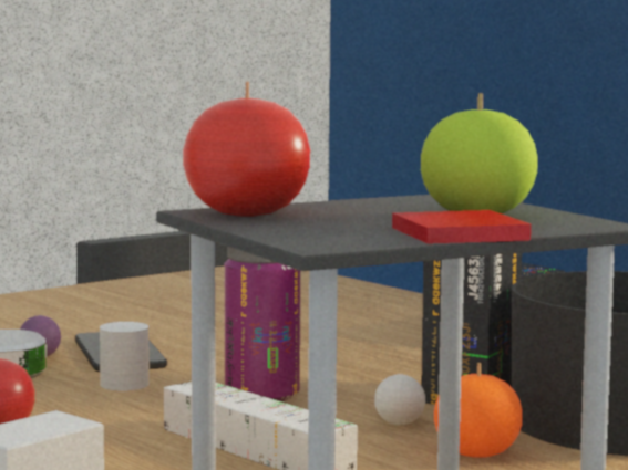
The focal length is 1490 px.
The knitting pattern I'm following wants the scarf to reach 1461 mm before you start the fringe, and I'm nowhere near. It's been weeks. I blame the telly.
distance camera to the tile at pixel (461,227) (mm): 801
